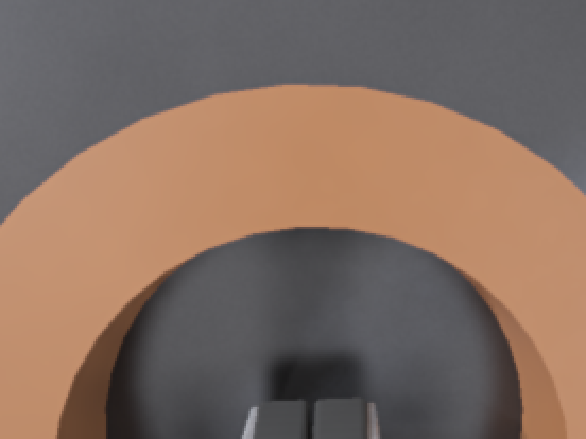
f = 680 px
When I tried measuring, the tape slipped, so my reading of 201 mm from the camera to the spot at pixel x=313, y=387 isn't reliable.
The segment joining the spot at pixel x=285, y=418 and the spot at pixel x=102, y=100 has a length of 61 mm.
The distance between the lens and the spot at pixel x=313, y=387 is 121 mm.
